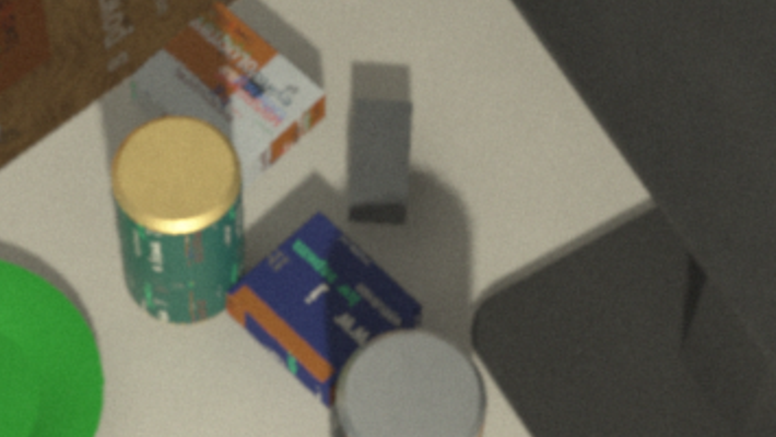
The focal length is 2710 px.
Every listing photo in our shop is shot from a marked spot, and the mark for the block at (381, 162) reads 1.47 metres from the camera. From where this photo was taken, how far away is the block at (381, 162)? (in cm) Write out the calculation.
Depth ≈ 147.0 cm (your figure)
No estimate is needed, so the answer is 147.0 cm.
